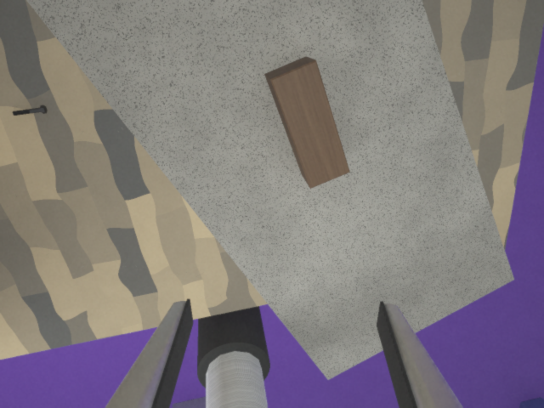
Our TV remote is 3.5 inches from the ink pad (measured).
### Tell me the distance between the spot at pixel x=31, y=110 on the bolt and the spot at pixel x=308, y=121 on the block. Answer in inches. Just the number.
9.3

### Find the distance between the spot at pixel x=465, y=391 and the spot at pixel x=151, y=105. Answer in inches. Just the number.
79.3

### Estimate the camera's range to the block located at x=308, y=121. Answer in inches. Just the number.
13.2

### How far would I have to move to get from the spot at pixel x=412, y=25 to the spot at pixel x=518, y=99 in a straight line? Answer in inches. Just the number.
5.7

